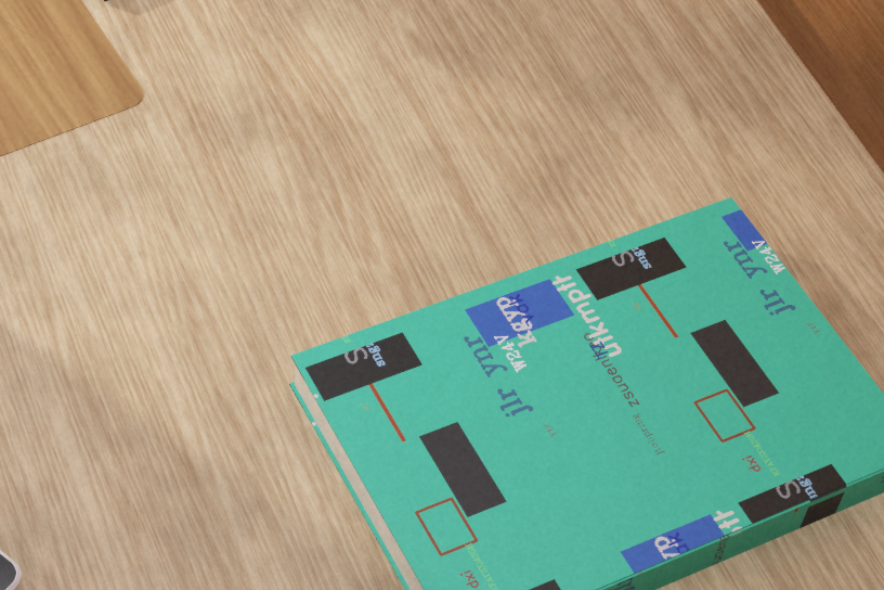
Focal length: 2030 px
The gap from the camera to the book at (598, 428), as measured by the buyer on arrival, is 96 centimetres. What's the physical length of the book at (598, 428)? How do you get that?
Depth ~ 96.0 cm, as given
Endpoints: (365, 518), (827, 322)
Apparent size = sqrt((827 - 365)**2 + (518 - 322)**2) = 502 px
Actual size = depth * apparent size / focal length = 96.0 * 502 / 2030 = 23.7 cm
